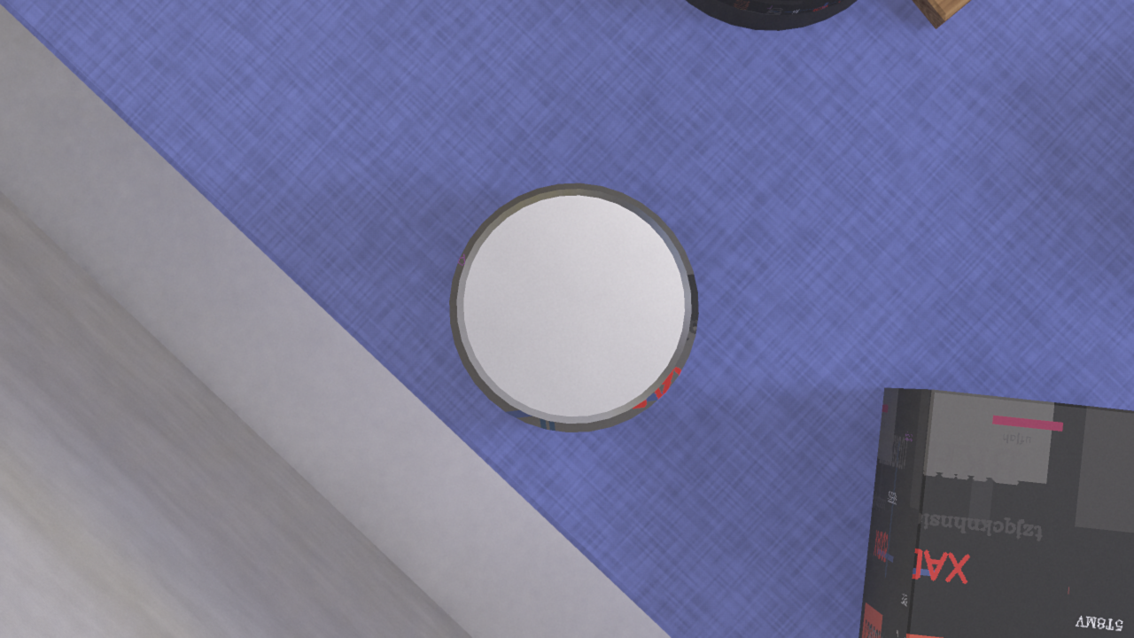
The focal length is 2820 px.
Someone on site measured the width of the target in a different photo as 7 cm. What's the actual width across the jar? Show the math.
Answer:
Depth ≈ 80.9 cm
Endpoints: (449, 307), (698, 307)
Span in pixels = 698 − 449 = 249 px
Physical span = depth × span in pixels ÷ focal length = 80.9 × 249 ÷ 2820 = 7.1 cm
